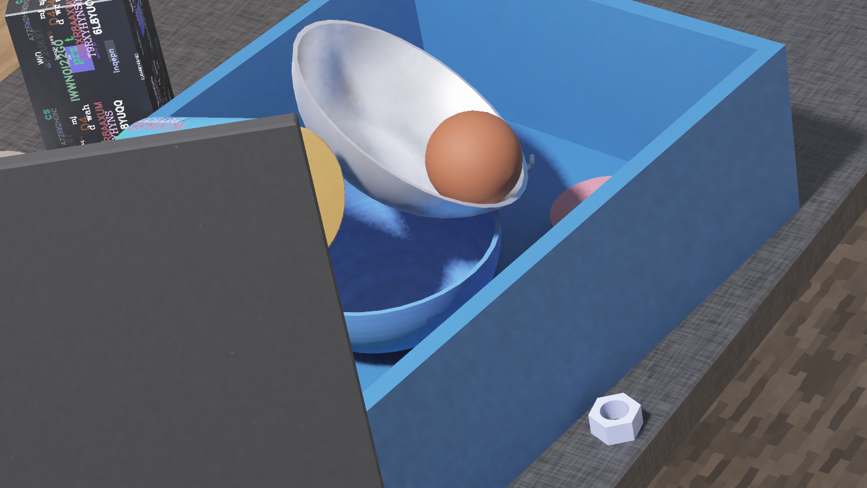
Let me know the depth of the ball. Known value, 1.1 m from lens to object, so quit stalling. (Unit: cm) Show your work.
Depth = 110.0 cm, as given
So the depth is 110.0 cm.
